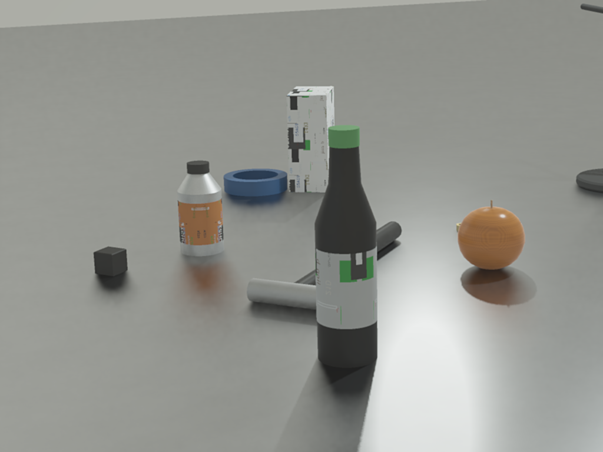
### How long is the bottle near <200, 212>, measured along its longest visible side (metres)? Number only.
0.13

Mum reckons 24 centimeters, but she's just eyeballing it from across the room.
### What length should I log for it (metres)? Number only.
0.13

